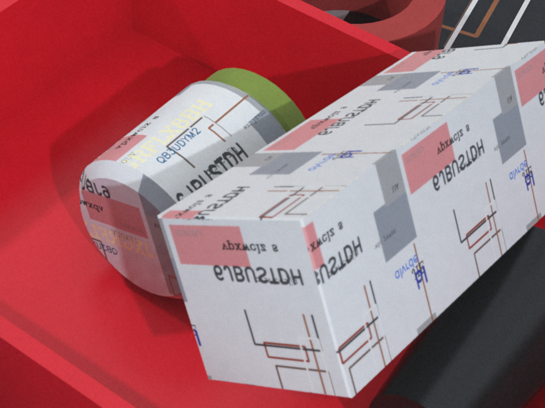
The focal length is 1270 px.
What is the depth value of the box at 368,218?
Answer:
47.4 cm
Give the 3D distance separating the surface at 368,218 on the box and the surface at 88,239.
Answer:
21.7 cm
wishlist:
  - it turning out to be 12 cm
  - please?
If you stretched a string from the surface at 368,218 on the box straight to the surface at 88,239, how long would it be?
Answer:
21.7 cm
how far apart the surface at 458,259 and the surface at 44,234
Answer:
23 cm
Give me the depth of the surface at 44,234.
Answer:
64.8 cm
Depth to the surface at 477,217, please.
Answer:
53.5 cm
